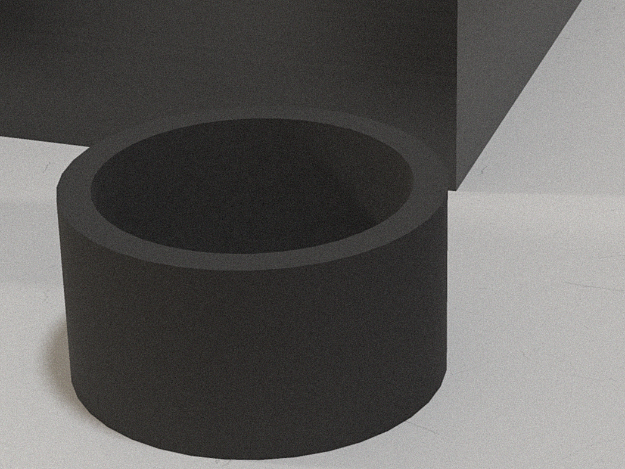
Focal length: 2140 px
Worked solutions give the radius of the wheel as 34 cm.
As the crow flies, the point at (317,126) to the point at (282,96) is 8 cm.
